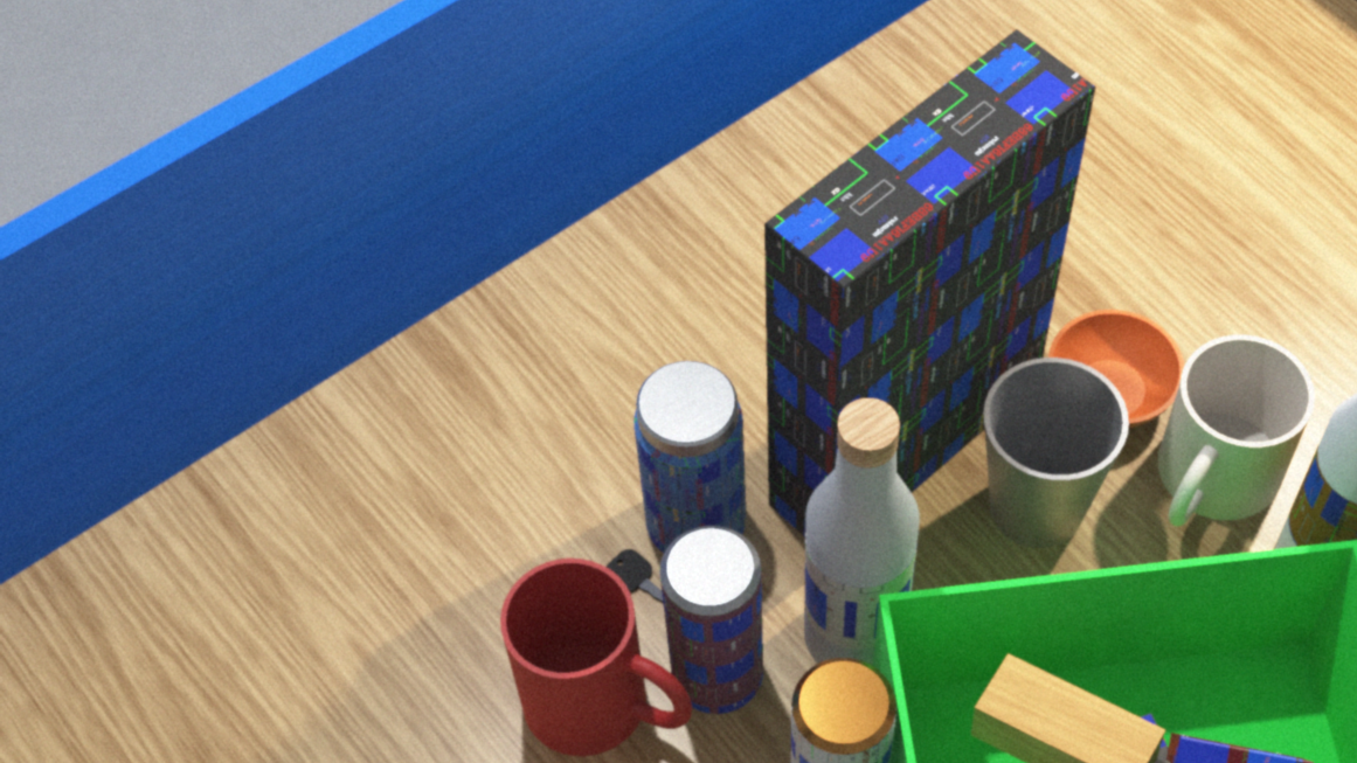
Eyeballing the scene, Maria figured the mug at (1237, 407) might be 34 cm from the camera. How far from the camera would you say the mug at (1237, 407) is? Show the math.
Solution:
Actual size ≈ 7.4 cm
Endpoints: (1169, 416), (1293, 454)
Size in pixels = √((1293 - 1169)² + (454 - 416)²) = 130 px
Focal length ≈ 2030 px
Distance from the camera = focal length · actual size / size in pixels = 2030 · 7.4 / 130 = 115.6 cm
